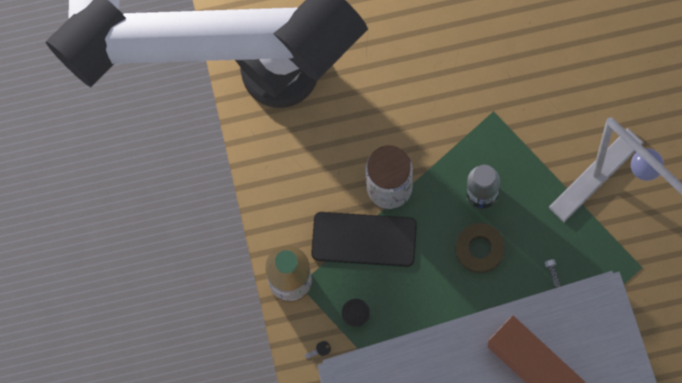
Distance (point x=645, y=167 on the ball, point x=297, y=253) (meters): 0.5
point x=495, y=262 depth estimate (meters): 4.35
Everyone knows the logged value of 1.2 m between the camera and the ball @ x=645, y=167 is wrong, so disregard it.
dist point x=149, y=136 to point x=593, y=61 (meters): 1.17
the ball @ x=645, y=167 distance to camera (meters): 4.07
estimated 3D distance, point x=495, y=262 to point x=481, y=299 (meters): 0.06
